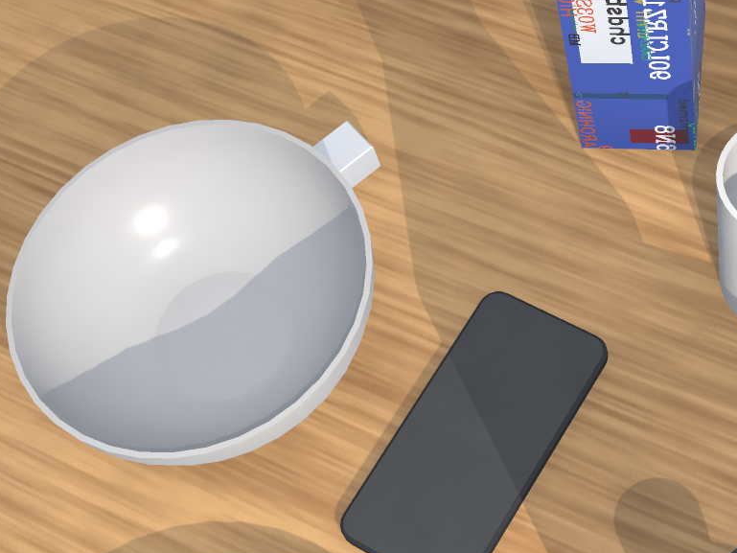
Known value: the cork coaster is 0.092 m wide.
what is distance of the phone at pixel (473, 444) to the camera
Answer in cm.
78.8
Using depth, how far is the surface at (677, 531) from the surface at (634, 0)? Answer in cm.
25.1
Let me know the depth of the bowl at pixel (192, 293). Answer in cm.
86.6
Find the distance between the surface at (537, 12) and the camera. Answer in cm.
91
